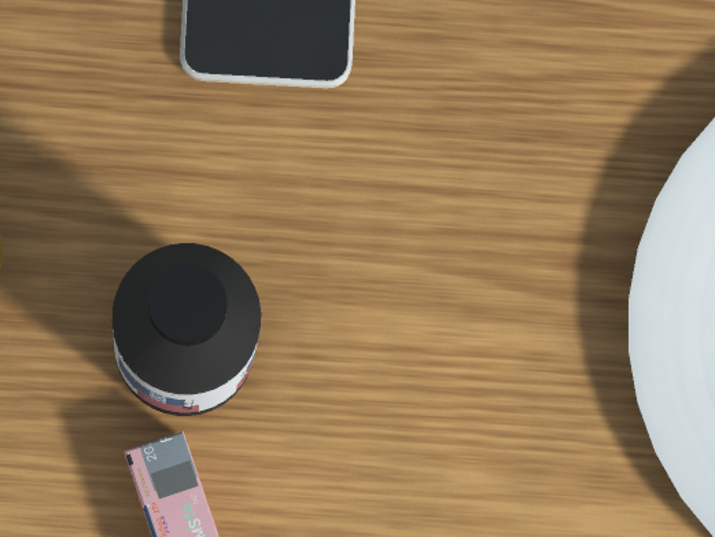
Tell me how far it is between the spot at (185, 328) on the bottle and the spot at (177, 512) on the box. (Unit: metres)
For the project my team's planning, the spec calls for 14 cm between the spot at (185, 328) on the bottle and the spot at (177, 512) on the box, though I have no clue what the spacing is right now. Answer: approximately 0.13 meters
